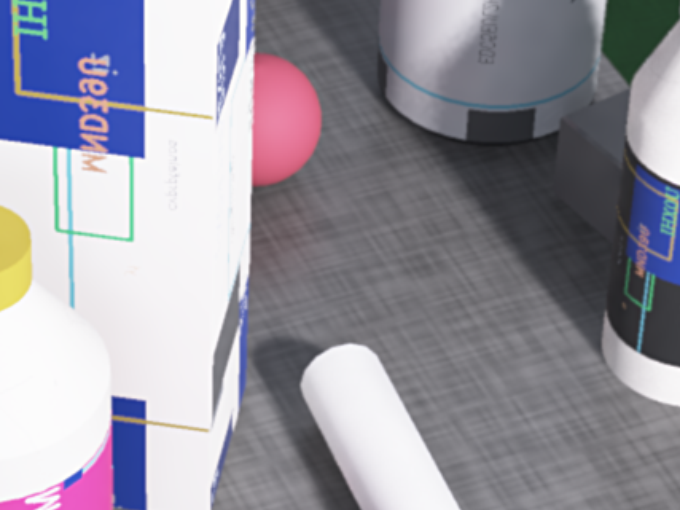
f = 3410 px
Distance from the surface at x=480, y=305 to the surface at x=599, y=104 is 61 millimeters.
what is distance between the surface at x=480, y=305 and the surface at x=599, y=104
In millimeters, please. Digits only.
61

